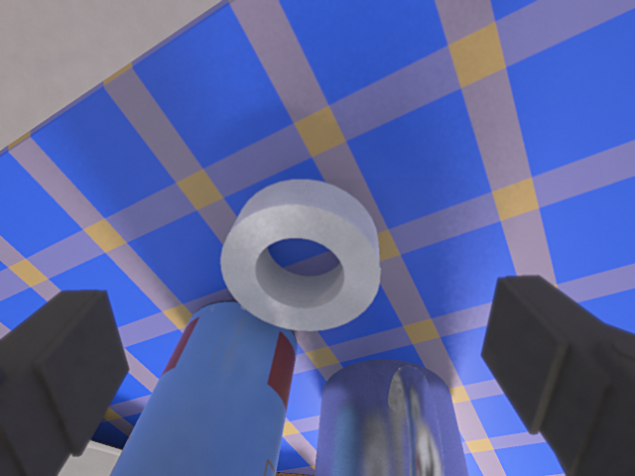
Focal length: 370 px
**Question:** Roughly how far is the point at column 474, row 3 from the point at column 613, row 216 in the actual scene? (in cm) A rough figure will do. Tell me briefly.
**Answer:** Roughly 9 cm.

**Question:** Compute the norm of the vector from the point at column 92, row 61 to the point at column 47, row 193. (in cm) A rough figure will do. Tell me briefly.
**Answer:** Roughly 94 cm.

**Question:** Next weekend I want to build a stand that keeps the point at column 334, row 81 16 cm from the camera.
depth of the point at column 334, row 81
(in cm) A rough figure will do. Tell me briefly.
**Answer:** 11 cm, roughly.

